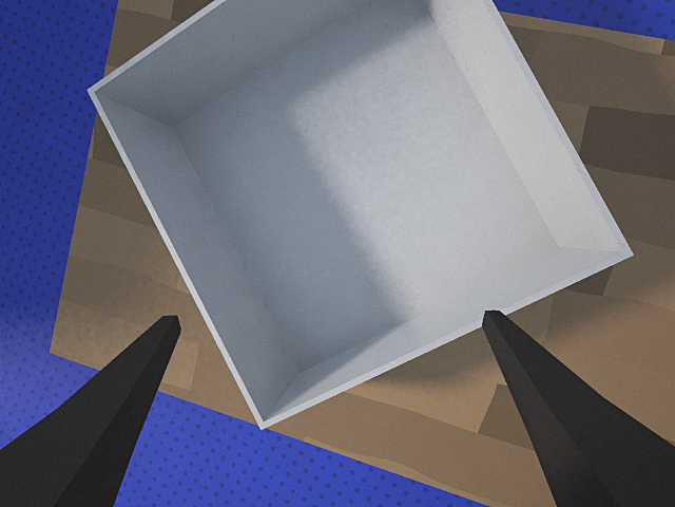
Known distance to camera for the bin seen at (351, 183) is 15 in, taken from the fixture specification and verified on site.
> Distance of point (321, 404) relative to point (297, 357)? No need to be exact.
2 in
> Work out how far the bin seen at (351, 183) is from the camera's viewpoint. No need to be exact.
15 in
